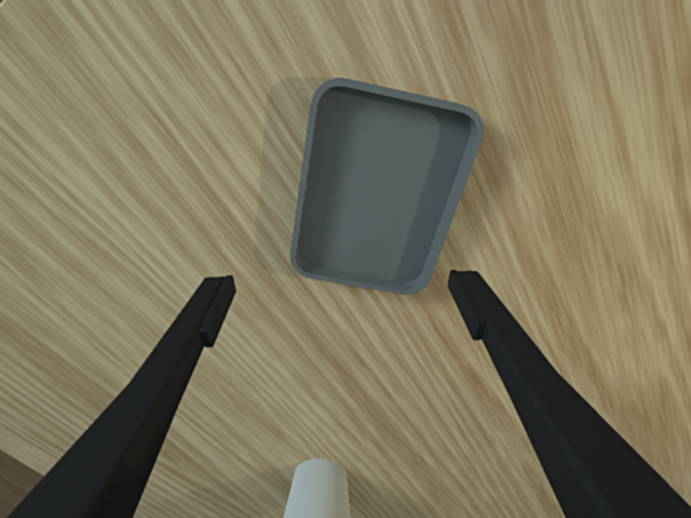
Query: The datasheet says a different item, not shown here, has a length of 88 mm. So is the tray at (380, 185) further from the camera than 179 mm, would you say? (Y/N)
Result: Y
